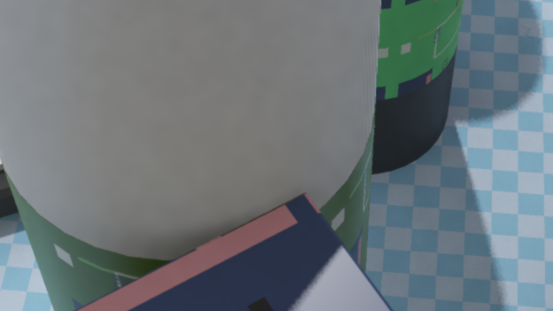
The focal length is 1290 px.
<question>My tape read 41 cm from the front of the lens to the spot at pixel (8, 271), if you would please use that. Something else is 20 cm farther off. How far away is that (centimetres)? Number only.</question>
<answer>61</answer>
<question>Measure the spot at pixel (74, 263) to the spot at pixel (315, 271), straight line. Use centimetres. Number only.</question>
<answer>5</answer>
